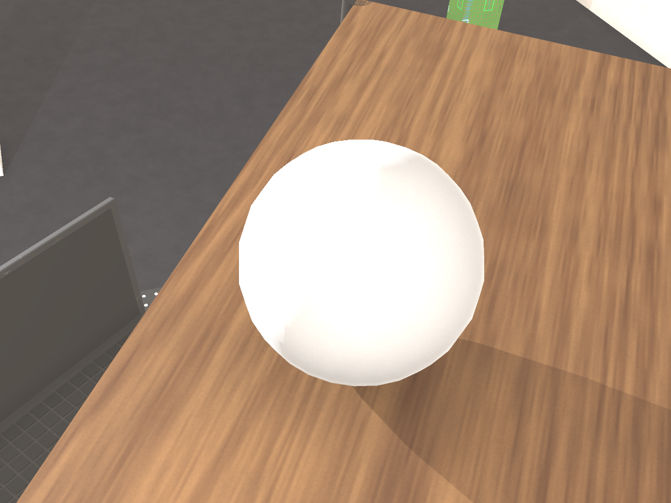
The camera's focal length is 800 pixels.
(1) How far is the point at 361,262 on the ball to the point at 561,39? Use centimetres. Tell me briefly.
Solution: 352.5 cm
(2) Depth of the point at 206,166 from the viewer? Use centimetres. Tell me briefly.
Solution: It's about 263.3 cm away.
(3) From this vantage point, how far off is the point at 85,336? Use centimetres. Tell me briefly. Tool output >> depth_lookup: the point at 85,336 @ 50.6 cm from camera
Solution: The camera is 50.6 cm from the point at 85,336.
